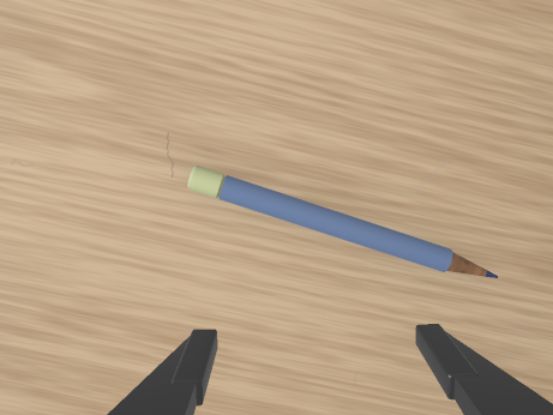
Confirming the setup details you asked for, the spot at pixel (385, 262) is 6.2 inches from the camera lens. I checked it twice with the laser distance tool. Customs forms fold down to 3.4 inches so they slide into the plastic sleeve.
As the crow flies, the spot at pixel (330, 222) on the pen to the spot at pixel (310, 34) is 2.1 inches.
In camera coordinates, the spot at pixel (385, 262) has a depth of 6.2 inches.
